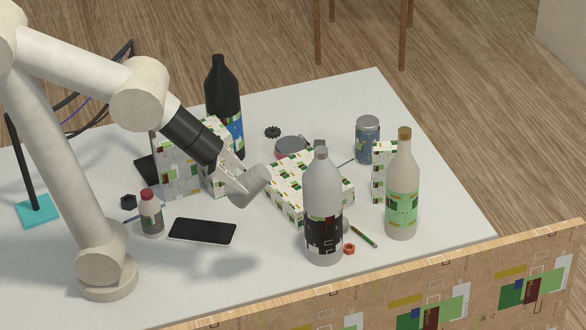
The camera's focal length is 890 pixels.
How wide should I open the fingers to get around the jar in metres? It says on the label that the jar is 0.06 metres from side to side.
0.06 metres.

